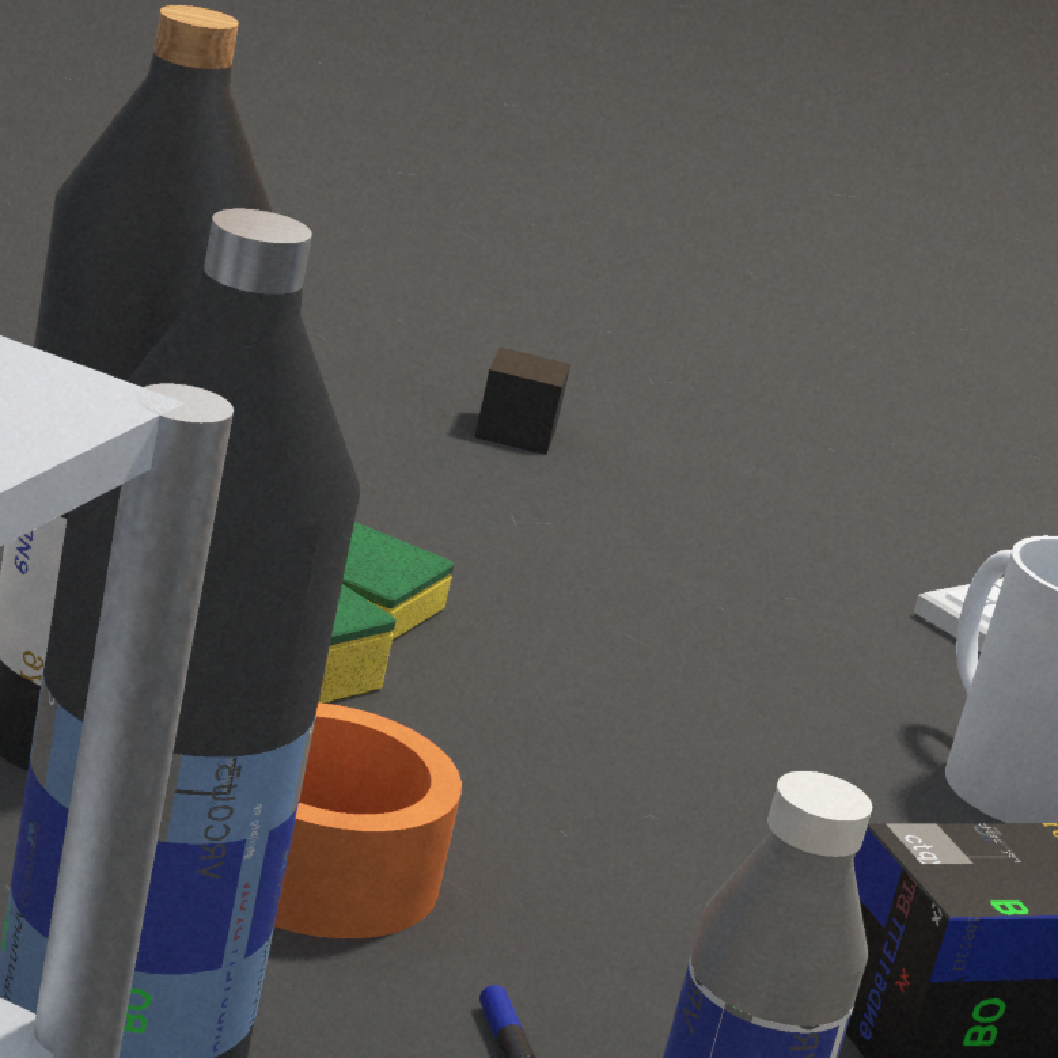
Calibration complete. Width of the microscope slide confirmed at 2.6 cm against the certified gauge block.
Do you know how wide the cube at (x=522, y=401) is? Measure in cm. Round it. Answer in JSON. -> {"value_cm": 4}
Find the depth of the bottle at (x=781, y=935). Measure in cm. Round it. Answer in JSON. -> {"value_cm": 85}
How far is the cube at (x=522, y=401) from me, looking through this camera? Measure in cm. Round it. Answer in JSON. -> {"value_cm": 154}
